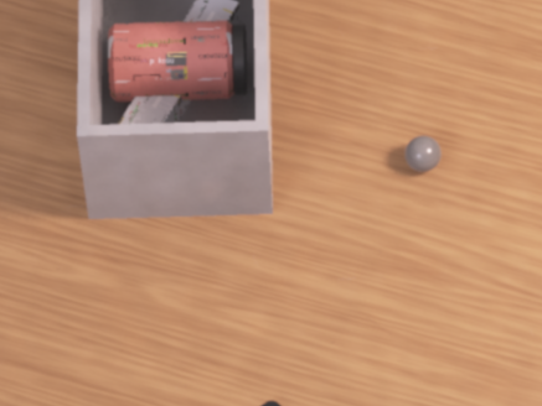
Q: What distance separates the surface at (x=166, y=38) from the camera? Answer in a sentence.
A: The distance from the camera to the surface at (x=166, y=38) is 3.91 m.
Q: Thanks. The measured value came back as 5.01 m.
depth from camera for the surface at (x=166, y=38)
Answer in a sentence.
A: The range from the camera to the surface at (x=166, y=38) is 5.01 m.
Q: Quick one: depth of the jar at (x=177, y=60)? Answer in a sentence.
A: In camera coordinates, the jar at (x=177, y=60) has a depth of 5 m.
